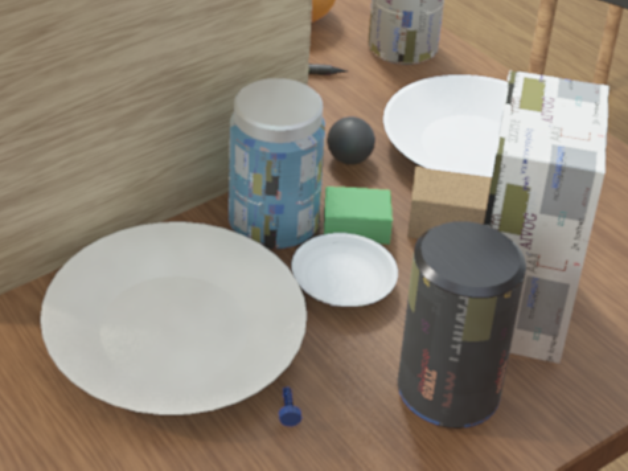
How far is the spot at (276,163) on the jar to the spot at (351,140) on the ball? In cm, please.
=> 13.2 cm
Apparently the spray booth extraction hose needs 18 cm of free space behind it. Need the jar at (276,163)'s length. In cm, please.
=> 12.7 cm
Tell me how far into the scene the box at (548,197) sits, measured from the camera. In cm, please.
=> 72.3 cm
